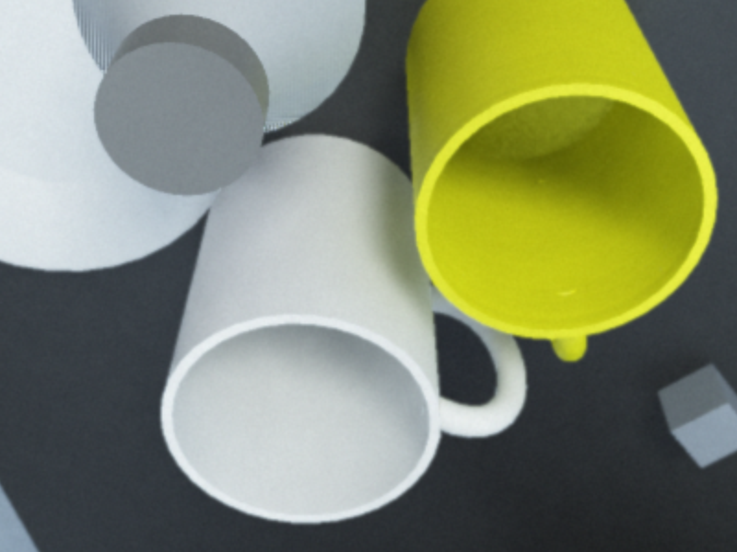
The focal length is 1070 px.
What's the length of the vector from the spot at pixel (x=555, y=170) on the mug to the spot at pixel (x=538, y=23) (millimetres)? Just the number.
93

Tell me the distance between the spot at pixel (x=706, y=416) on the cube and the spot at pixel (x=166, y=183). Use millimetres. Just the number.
315

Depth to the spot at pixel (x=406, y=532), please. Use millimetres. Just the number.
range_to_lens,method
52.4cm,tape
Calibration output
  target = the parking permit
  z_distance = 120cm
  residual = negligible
524

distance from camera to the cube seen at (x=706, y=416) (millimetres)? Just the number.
444

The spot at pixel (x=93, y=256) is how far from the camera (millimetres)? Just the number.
413

